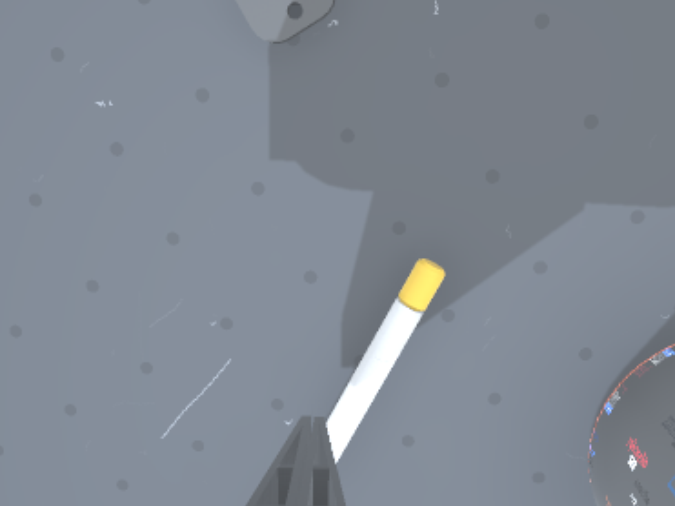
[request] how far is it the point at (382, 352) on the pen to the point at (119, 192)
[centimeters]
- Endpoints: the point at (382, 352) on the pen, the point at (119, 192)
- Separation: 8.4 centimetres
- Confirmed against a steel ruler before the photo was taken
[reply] As the crow flies, the point at (382, 352) on the pen to the point at (119, 192) is 8.4 centimetres.
